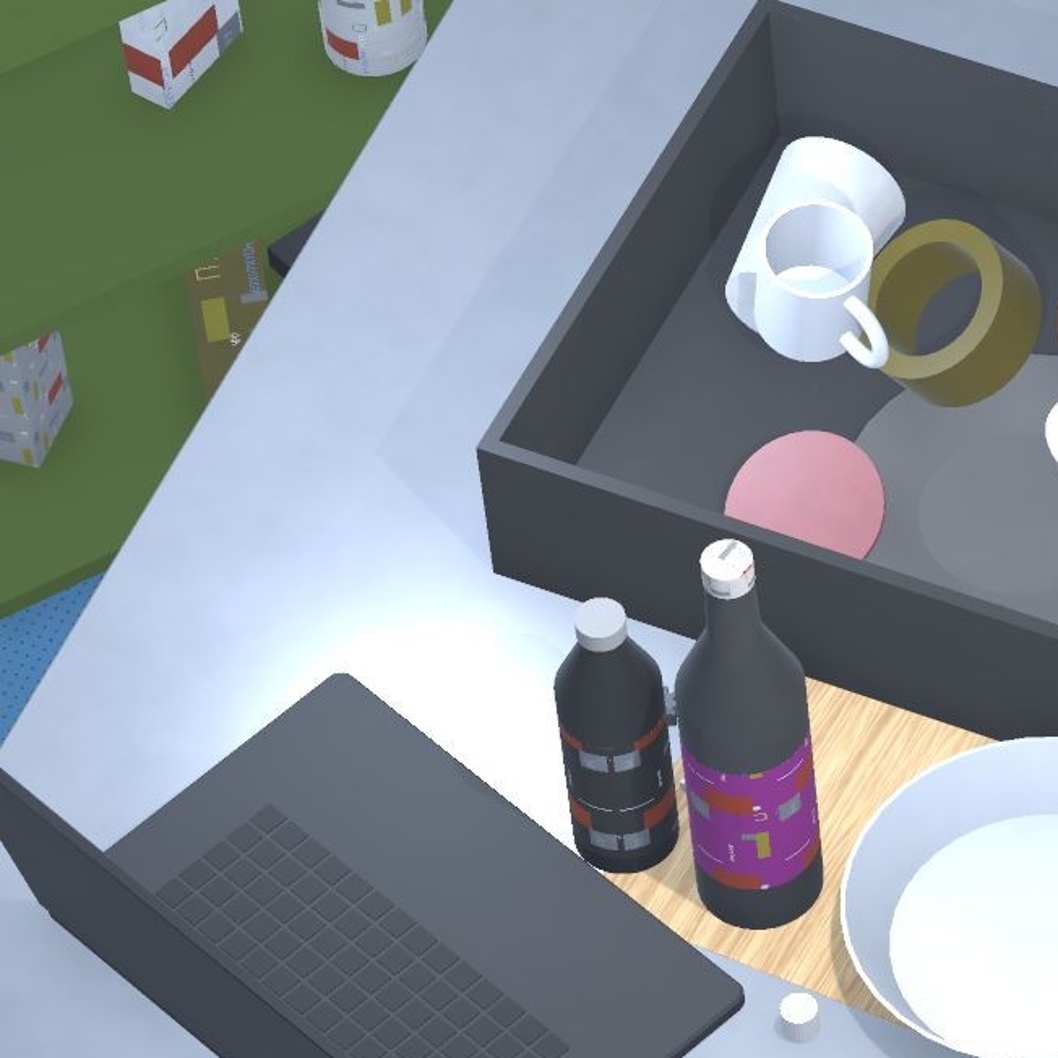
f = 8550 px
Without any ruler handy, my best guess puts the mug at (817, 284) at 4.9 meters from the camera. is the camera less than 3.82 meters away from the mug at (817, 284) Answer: no
